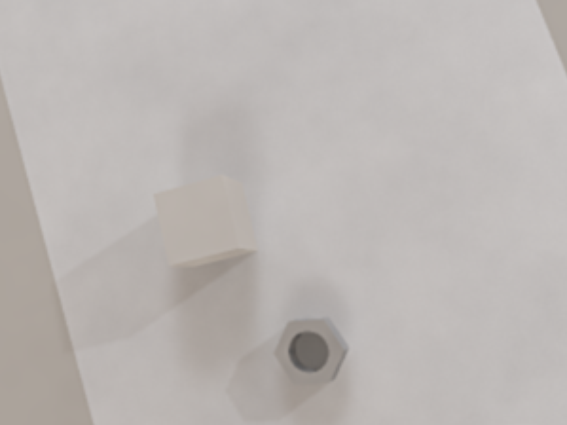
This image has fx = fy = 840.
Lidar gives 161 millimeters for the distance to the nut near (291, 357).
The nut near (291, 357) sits 161 millimeters from the camera.
